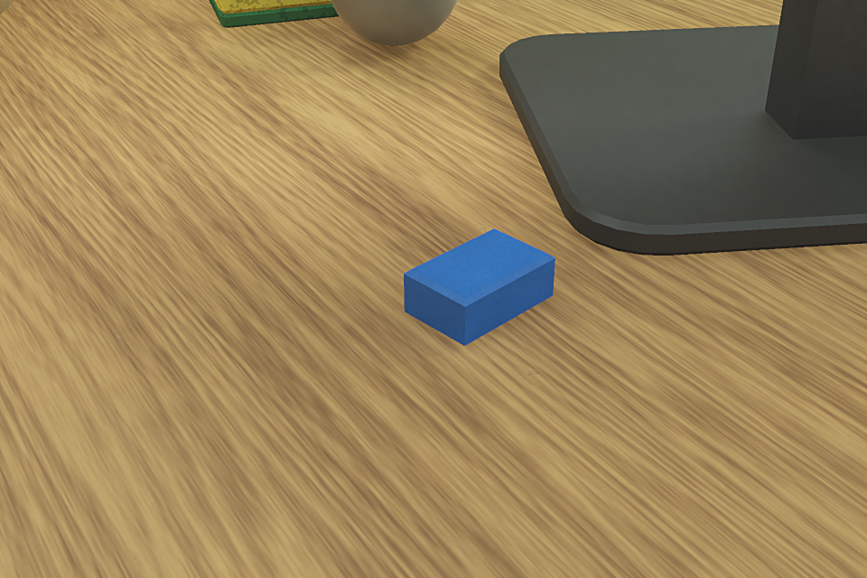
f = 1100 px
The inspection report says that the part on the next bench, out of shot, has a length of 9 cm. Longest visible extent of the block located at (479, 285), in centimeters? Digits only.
4
